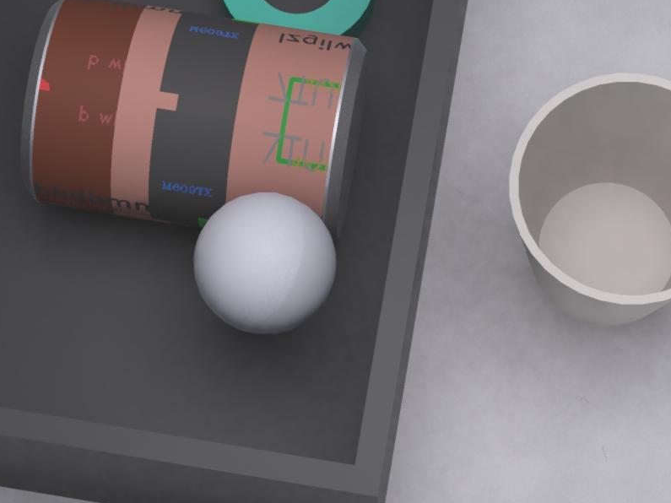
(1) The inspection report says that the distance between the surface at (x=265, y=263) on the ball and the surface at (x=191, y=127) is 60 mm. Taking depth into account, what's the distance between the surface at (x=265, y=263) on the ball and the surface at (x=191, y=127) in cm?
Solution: 6 cm
